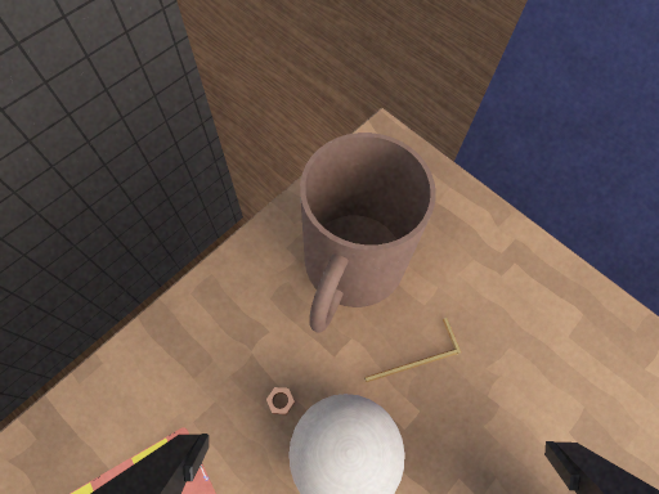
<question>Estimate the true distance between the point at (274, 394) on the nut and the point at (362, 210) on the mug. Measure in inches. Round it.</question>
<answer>I'd say 6 inches.</answer>
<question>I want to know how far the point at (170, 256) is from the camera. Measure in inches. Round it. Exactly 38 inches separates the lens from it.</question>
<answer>The depth is 38 inches.</answer>
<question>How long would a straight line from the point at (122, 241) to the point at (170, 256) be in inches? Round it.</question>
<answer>Straight line: 6 inches.</answer>
